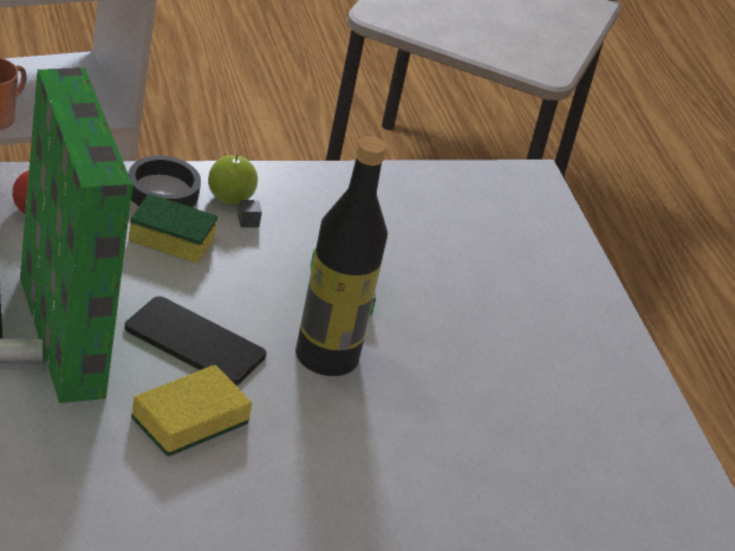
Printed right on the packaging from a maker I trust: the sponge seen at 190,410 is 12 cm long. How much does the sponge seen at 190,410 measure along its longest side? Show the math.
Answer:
Real size ≈ 12.0 cm (given)
There's nothing to calculate: the length is 12.0 cm.
